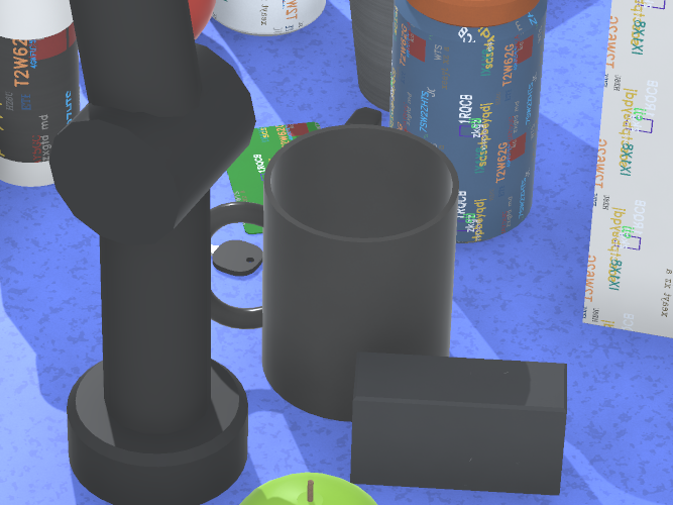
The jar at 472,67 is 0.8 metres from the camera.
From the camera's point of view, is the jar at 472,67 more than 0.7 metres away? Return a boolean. True
